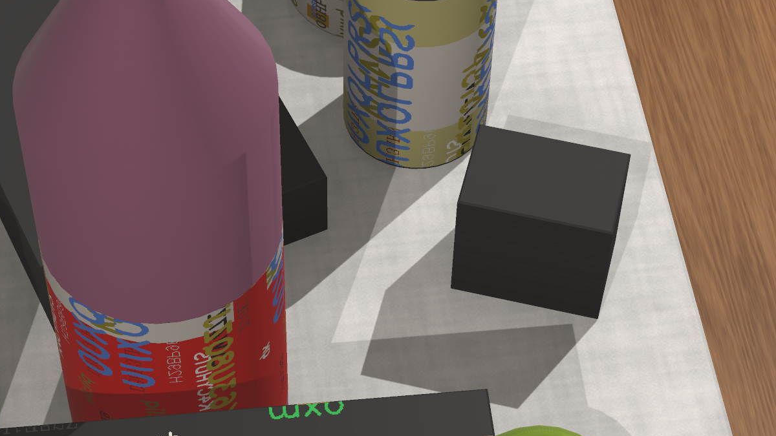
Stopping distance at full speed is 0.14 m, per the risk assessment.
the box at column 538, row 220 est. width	0.066 m
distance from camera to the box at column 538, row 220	0.914 m
